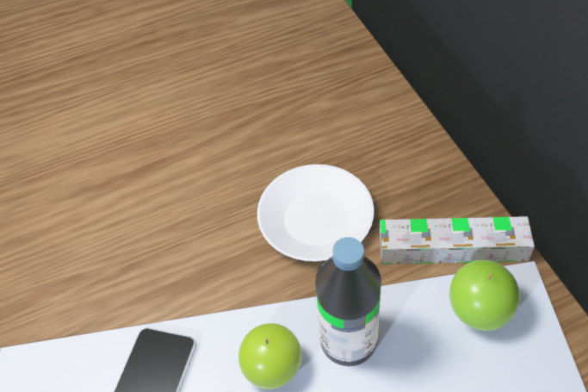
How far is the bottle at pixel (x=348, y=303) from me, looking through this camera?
69.1 cm
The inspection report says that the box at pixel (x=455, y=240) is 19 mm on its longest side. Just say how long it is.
That 19 mm doesn't fit this picture. I'd estimate 19 cm.
